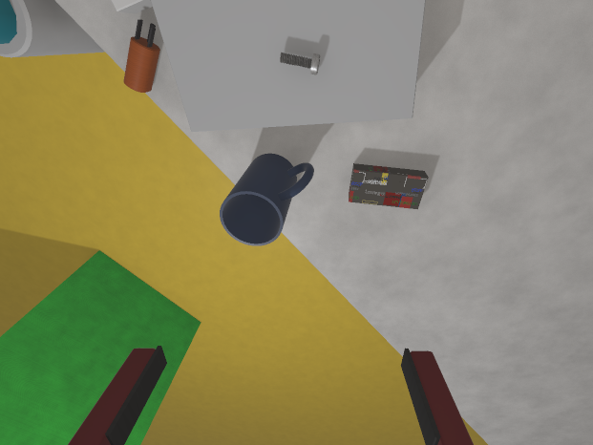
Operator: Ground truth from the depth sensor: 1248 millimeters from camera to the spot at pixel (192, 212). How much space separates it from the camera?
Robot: 1248 millimeters
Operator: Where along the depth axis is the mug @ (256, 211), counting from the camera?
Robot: 365 millimeters
